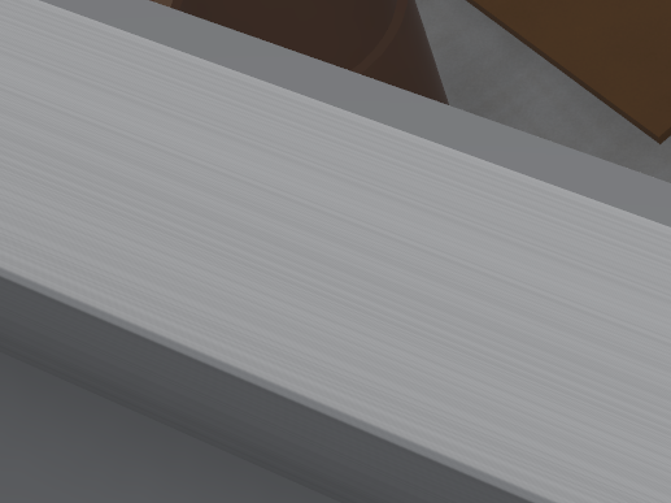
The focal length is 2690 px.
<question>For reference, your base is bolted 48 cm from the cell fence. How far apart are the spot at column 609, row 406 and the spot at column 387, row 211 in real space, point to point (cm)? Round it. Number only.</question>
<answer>7</answer>
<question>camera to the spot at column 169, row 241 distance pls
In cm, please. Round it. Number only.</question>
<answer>69</answer>
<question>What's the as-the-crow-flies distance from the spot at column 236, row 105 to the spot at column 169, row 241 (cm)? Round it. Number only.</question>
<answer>9</answer>
